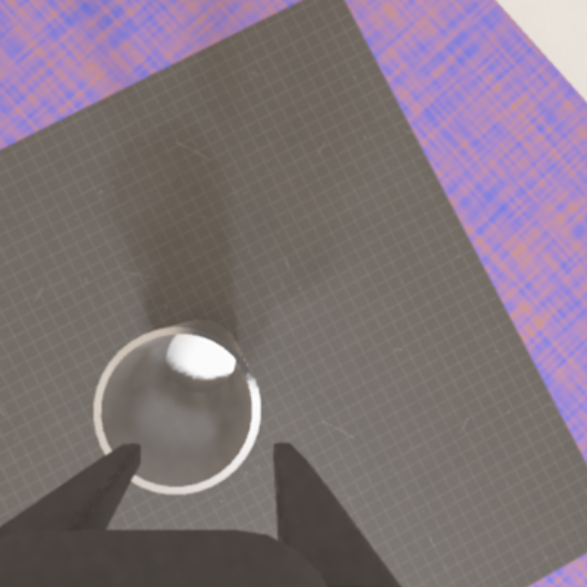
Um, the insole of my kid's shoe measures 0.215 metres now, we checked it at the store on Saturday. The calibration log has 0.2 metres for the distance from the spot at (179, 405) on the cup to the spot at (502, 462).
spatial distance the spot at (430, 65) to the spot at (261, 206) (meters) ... 0.138
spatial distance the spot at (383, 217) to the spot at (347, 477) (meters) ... 0.159
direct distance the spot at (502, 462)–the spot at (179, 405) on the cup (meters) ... 0.2
